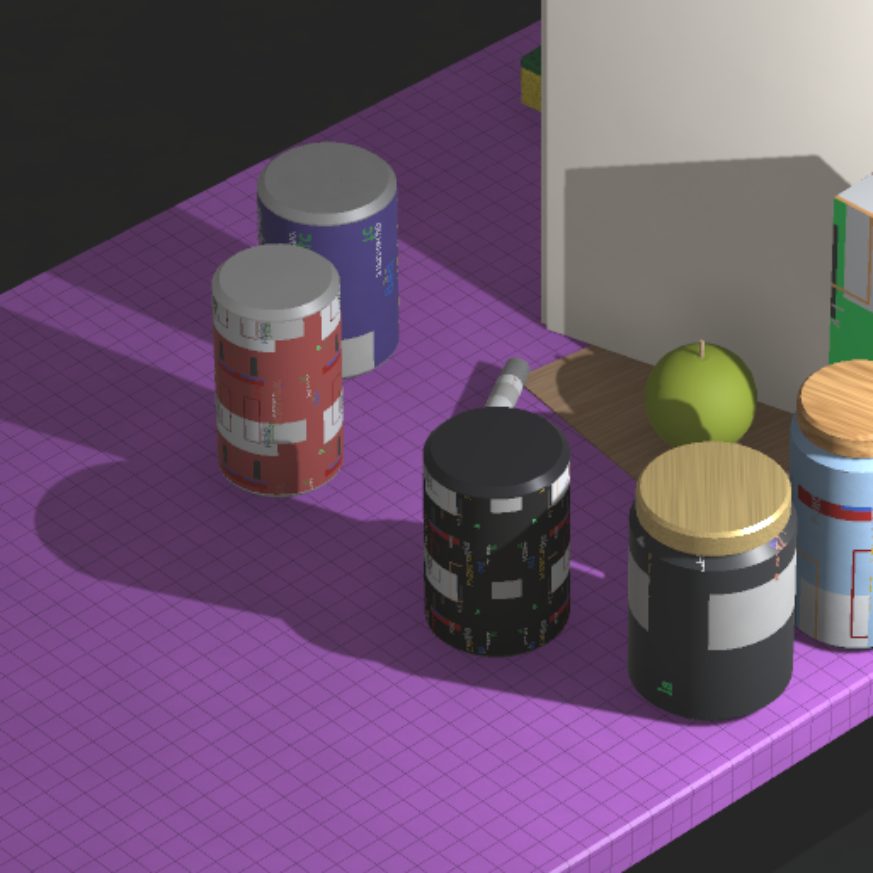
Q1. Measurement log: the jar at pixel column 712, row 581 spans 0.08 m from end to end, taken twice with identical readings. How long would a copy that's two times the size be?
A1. 0.16 m

